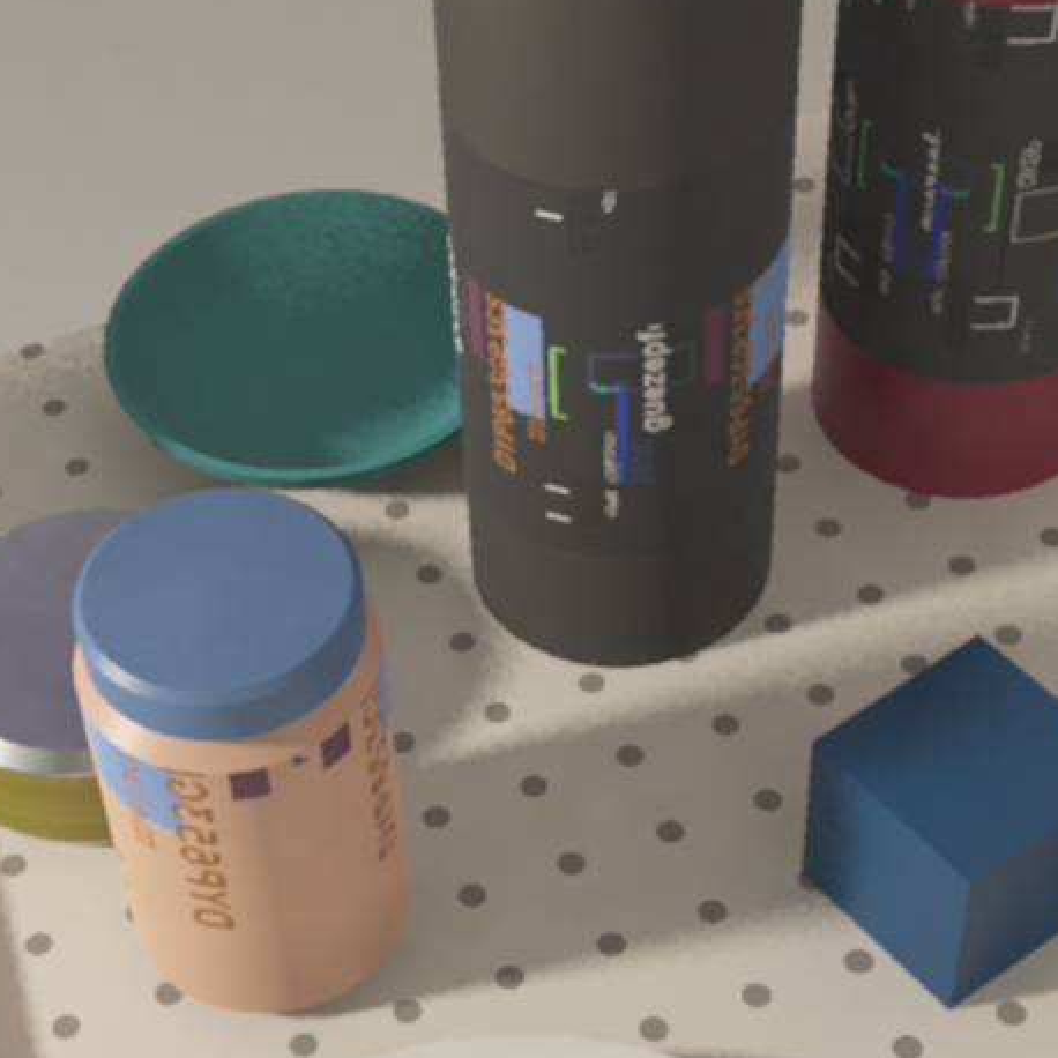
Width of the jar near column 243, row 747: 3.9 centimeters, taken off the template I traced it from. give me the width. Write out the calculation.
True span ≈ 3.9 cm (given)
So the width is 3.9 cm.
